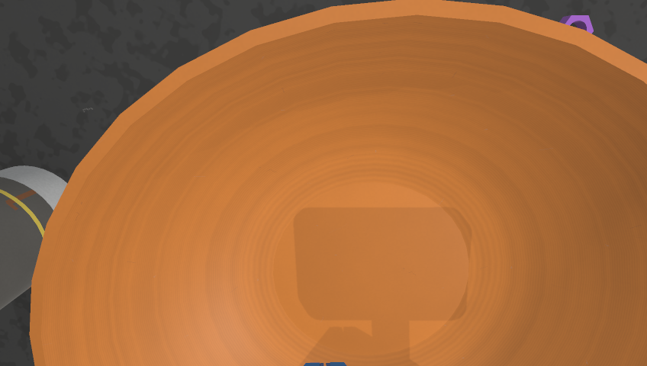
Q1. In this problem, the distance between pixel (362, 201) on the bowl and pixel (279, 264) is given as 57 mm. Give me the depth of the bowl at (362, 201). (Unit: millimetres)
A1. 196 mm

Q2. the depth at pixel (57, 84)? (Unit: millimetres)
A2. 187 mm

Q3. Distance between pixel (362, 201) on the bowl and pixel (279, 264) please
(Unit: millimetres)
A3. 57 mm

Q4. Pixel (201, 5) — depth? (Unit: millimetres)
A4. 175 mm

